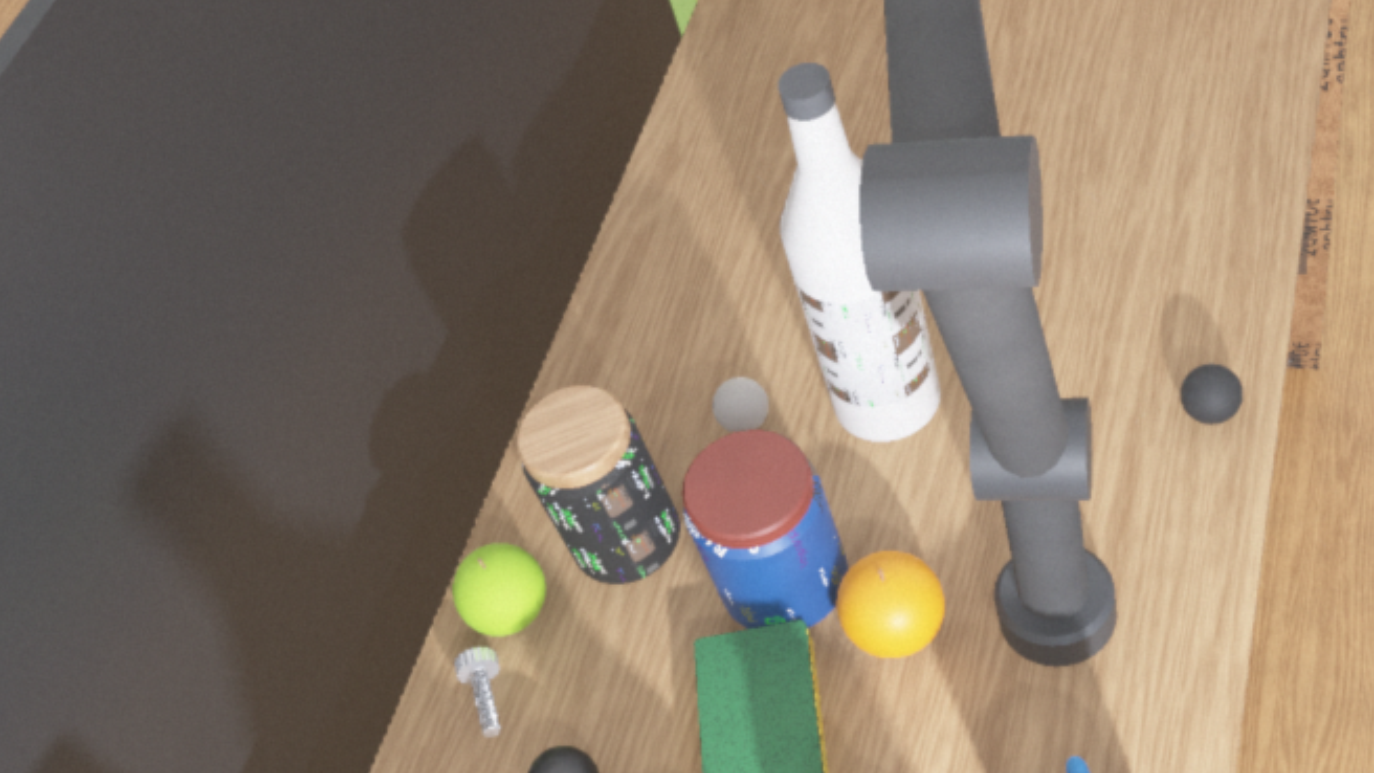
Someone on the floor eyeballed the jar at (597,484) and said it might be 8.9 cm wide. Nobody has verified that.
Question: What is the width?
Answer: 7.3 cm

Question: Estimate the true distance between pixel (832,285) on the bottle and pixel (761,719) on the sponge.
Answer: 26.9 cm

